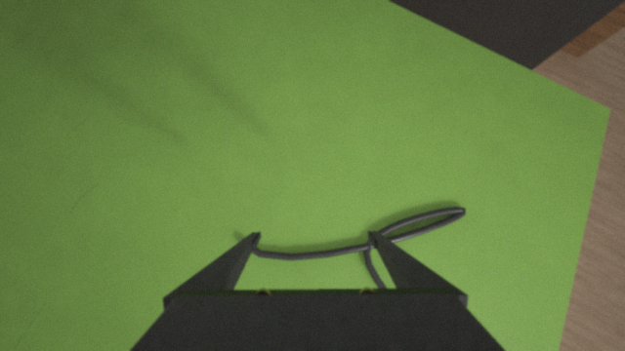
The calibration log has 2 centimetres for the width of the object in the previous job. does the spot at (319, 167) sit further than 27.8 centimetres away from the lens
no
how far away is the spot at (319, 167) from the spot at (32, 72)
29.6 centimetres
